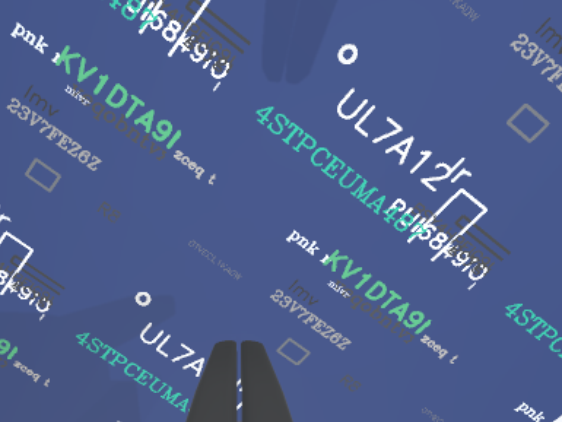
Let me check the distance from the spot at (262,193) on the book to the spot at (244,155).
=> 0.9 centimeters
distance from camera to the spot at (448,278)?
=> 12.9 centimeters
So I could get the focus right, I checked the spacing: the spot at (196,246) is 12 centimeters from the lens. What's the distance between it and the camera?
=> 12 centimeters
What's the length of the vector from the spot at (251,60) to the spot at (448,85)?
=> 3.8 centimeters
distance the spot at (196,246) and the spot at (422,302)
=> 5.2 centimeters
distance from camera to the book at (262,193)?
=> 11.6 centimeters
